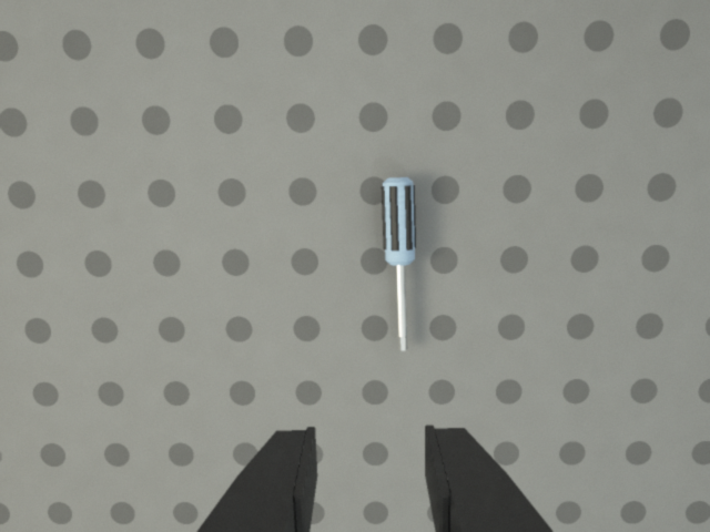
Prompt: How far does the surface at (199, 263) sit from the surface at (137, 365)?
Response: 87 mm

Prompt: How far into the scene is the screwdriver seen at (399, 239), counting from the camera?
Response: 318 mm

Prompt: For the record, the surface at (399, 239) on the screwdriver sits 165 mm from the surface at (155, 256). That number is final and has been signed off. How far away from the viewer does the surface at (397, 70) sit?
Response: 321 mm

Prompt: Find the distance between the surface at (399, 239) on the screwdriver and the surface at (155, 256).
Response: 165 mm

